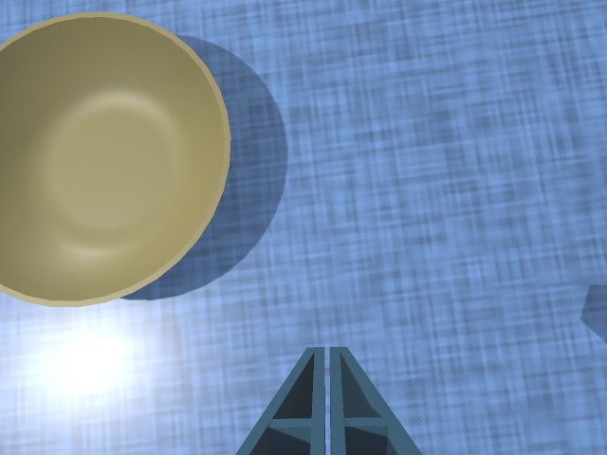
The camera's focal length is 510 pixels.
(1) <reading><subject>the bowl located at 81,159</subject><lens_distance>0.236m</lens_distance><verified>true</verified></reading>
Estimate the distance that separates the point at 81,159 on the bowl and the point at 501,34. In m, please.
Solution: 0.197
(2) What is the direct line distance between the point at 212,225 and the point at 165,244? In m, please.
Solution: 0.022
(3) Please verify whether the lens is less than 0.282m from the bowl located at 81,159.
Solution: Yes.
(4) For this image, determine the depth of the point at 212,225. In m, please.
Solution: 0.227
